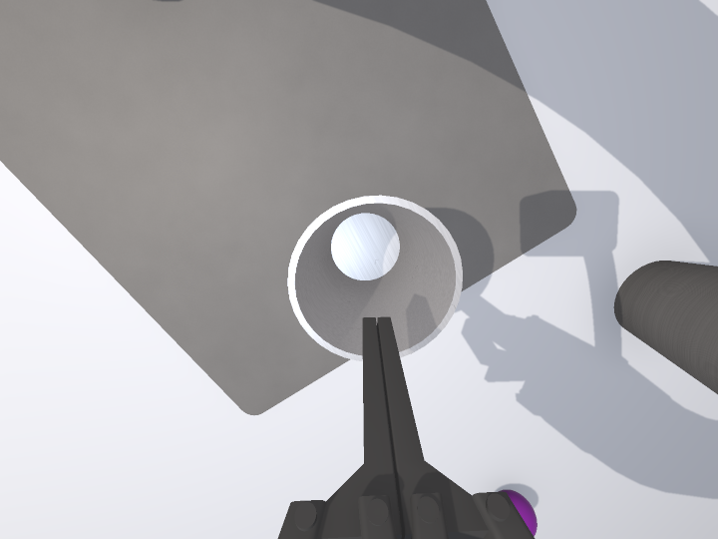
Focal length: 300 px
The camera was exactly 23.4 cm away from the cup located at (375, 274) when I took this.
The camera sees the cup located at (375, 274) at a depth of 23.4 cm.
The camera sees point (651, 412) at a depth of 29.1 cm.
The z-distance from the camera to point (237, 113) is 20.3 cm.
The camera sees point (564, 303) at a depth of 25.5 cm.
